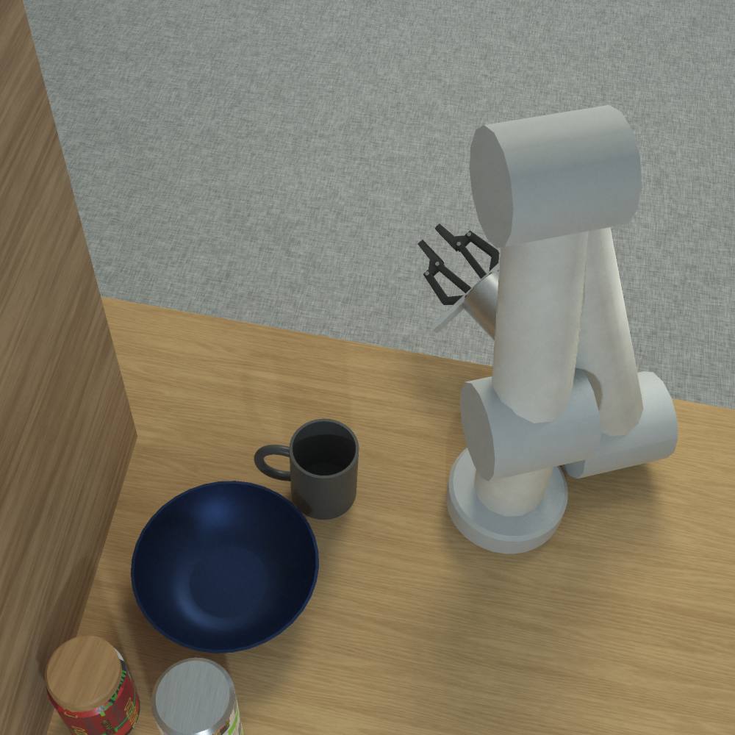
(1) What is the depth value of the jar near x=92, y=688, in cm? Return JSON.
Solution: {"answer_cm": 84.3}
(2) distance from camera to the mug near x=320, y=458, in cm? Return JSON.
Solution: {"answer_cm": 108.5}
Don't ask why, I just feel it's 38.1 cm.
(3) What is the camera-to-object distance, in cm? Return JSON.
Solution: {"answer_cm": 108.5}
